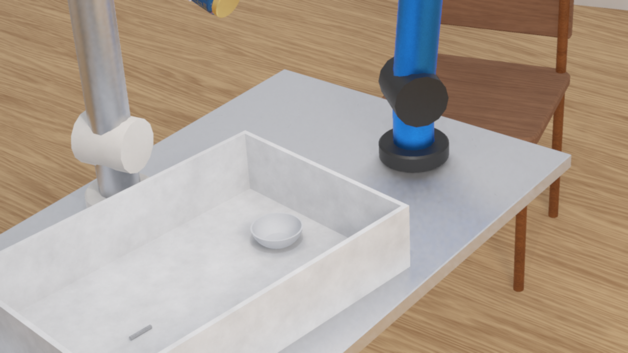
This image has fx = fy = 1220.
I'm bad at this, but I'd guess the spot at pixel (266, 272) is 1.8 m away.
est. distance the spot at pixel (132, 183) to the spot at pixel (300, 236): 0.33 m
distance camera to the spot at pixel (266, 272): 2.04 m
